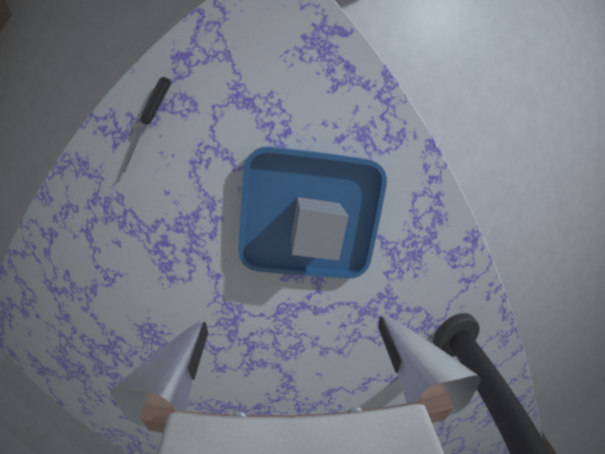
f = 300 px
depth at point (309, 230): 336 mm.
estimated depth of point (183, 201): 374 mm.
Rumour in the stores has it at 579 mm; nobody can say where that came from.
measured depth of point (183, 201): 374 mm.
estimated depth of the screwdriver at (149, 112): 318 mm.
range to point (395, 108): 351 mm.
